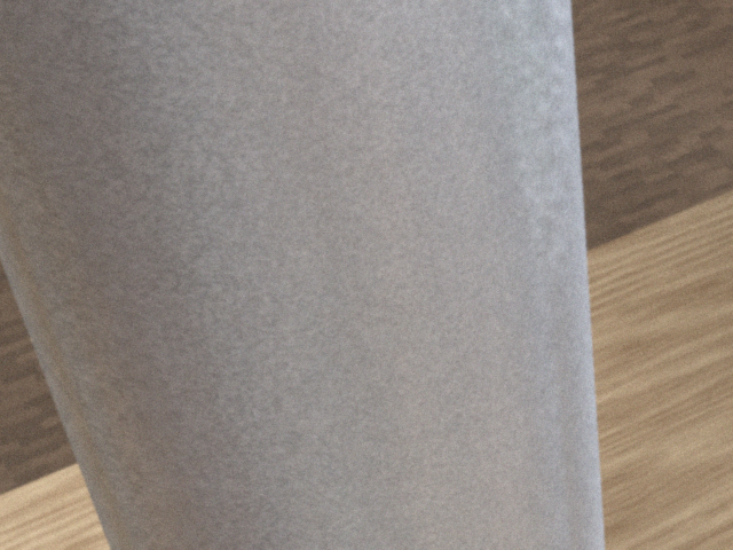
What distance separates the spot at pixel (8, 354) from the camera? 219.4 centimeters.
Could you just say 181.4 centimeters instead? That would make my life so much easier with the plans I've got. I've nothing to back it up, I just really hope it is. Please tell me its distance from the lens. 219.4 centimeters.
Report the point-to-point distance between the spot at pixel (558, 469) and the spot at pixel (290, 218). 7.7 centimeters.
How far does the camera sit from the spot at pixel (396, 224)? 20.6 centimeters.
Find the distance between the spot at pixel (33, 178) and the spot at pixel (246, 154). 2.9 centimeters.
